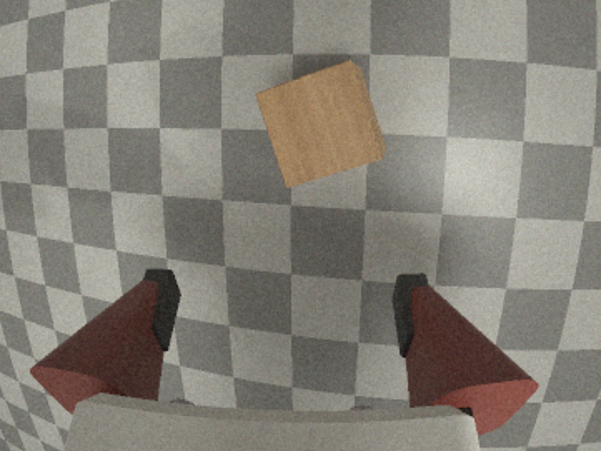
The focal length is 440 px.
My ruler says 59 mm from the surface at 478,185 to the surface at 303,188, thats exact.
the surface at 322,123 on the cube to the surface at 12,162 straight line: 162 mm
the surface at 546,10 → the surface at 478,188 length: 64 mm
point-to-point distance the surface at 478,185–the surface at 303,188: 59 mm
